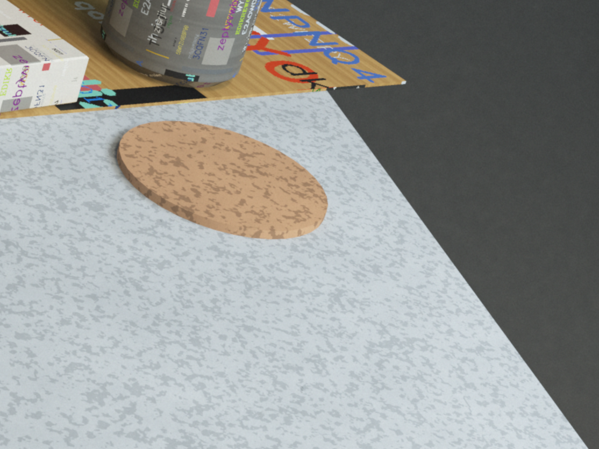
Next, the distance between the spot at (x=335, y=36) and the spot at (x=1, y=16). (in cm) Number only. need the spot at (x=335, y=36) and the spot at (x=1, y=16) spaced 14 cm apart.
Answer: 23.9
